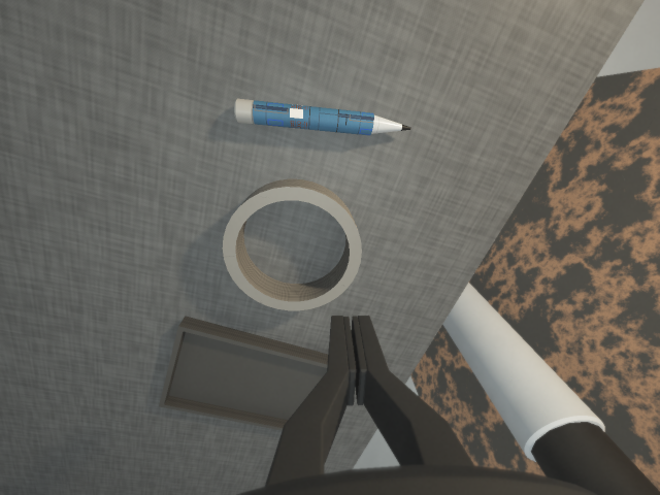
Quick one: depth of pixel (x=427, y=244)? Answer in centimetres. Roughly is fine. 21 cm.
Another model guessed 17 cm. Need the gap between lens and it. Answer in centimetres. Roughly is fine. 21 cm.
